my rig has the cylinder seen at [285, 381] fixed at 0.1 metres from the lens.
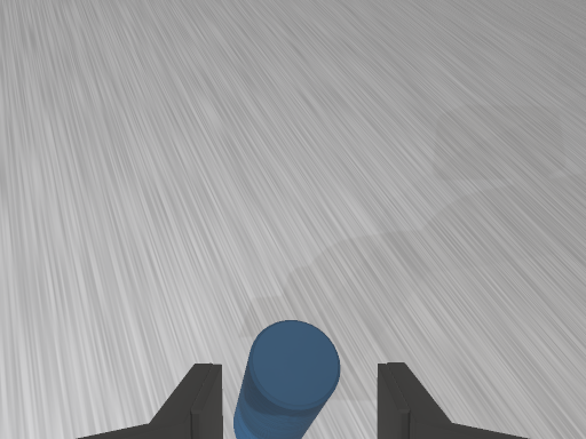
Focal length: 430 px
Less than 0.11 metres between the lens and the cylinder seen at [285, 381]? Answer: Yes.
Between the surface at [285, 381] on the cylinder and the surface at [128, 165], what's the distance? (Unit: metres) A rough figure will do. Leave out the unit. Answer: 0.14
